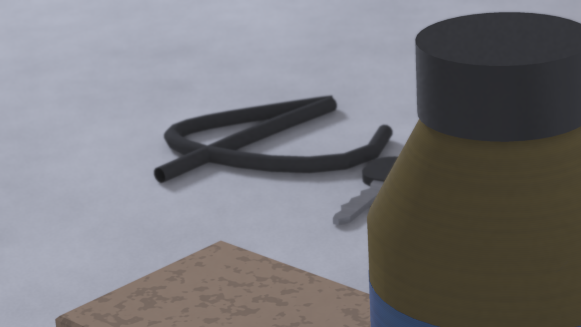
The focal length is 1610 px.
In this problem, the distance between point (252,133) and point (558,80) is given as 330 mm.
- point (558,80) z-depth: 315 mm
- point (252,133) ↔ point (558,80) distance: 330 mm
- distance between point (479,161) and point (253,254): 144 mm
